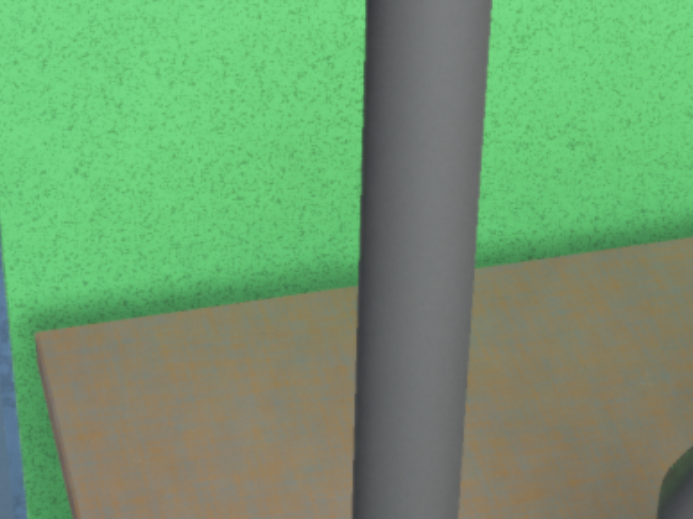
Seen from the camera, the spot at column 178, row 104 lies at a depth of 145.2 cm.
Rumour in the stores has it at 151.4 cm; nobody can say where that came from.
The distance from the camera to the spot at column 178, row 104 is 145.2 cm.
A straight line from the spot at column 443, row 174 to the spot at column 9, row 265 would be 73.8 cm long.
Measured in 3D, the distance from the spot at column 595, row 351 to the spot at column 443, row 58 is 70.7 cm.
